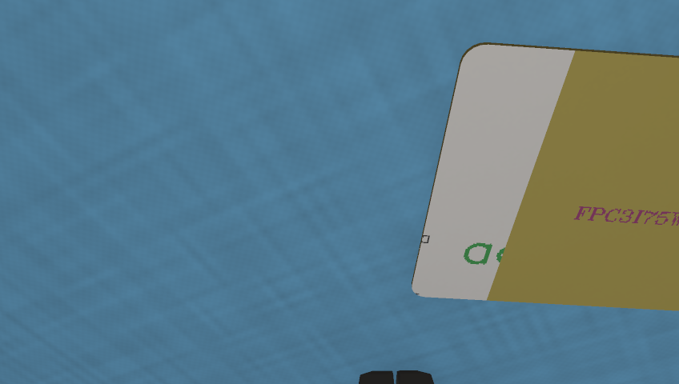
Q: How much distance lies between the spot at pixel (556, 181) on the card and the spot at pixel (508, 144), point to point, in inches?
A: 0.5 in
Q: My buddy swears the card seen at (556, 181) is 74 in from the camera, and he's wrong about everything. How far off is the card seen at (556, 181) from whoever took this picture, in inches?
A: 3.6 in
